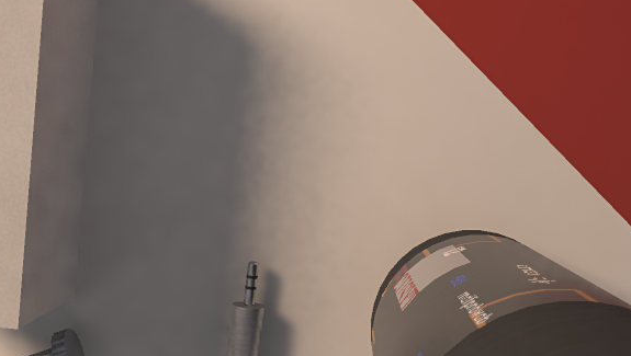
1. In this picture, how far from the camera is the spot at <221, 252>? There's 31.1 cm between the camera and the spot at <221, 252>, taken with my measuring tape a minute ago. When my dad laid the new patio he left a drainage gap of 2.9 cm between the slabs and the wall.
31.1 cm.
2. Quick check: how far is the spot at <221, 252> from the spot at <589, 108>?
Approximately 14.9 cm.
